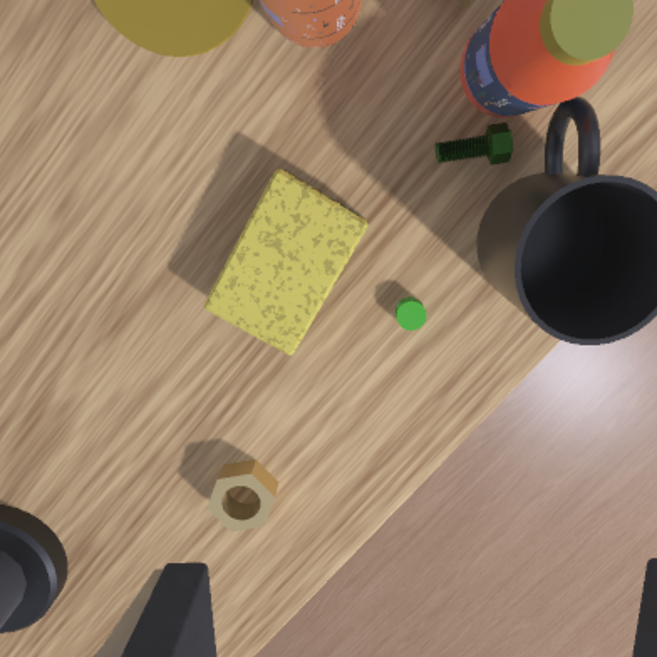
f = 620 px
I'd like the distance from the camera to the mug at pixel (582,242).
Around 36.2 centimeters.
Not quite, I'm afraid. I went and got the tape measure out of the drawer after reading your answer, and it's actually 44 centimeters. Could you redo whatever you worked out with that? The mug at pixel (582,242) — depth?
The answer is 44 centimeters.
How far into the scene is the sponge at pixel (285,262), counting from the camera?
That's 42.7 centimeters.
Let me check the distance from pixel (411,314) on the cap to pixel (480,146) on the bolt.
12.4 centimeters
